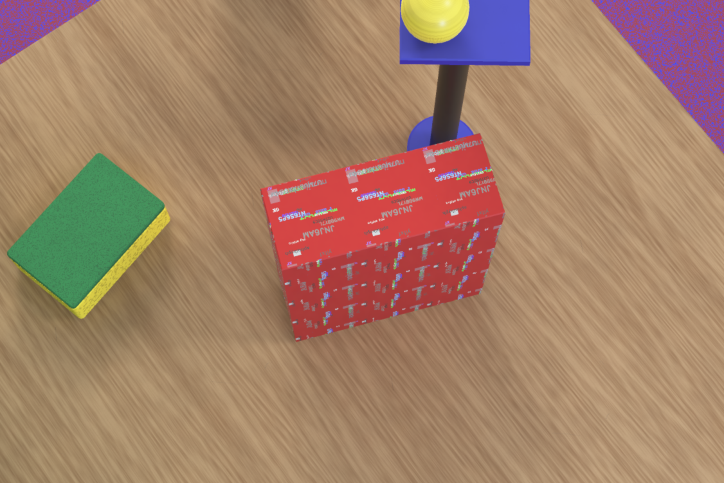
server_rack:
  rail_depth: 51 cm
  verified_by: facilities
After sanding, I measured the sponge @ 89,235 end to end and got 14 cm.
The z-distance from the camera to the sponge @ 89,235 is 137.7 cm.
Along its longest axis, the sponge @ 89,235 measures 14 cm.
